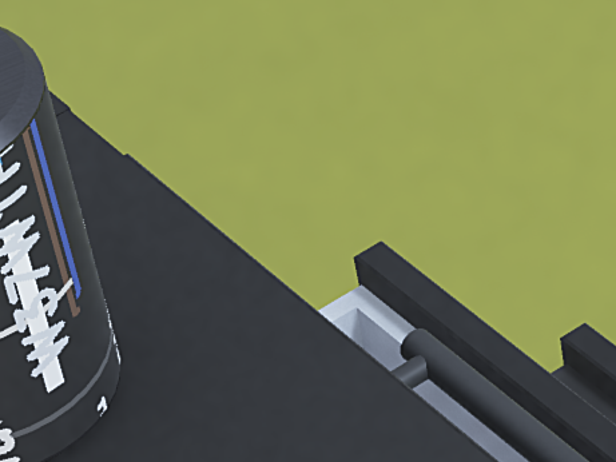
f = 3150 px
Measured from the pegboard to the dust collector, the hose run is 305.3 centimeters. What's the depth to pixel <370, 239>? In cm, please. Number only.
163.1
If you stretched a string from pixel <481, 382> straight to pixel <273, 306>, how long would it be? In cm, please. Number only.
7.3
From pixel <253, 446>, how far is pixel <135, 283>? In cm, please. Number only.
8.1
